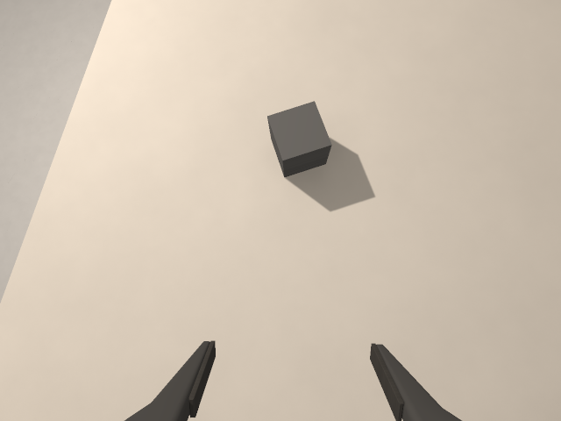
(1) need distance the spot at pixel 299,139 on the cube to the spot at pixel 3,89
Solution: 1.829 metres
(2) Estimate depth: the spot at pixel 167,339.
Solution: 0.217 metres
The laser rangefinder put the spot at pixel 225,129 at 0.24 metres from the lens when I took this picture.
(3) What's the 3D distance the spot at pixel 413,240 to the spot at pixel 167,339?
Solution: 0.201 metres
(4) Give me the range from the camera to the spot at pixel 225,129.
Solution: 0.24 metres
